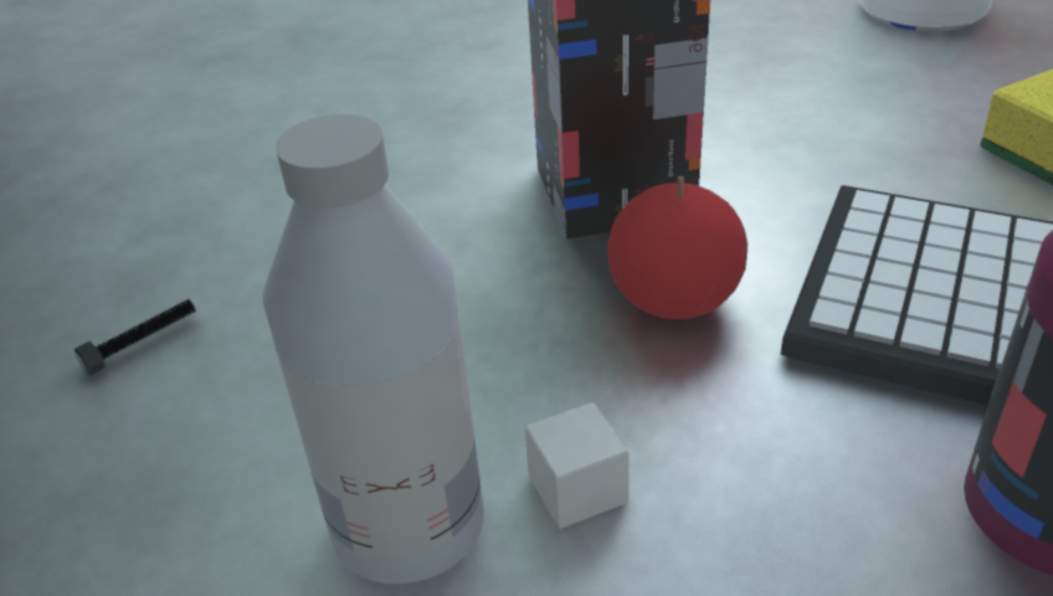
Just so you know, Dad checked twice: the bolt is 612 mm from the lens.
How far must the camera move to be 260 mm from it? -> 352 mm
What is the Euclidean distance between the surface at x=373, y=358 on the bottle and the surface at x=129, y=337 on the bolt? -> 292 mm
